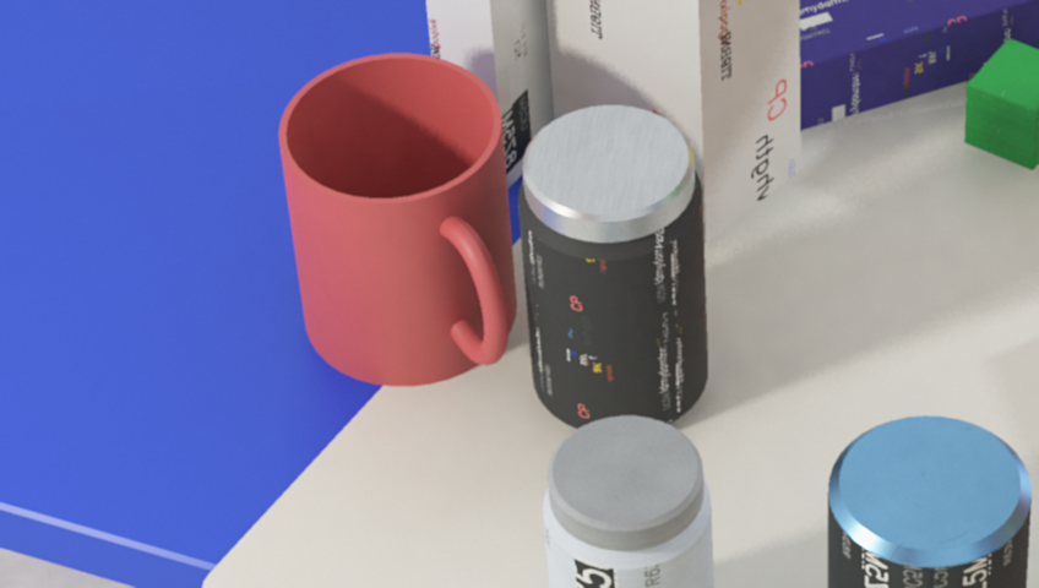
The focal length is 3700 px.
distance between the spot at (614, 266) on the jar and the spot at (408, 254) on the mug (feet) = 0.3
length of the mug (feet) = 0.5
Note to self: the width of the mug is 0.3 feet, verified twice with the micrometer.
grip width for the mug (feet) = 0.3
